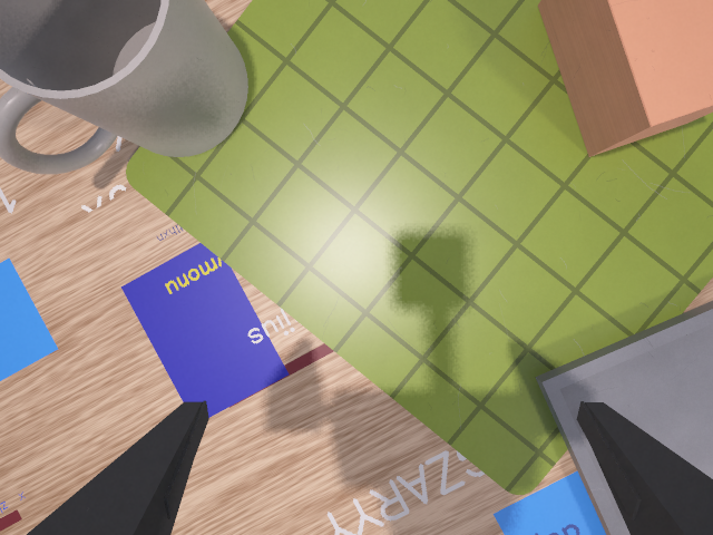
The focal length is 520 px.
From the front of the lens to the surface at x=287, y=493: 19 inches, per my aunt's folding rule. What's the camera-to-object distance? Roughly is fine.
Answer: 19 inches.
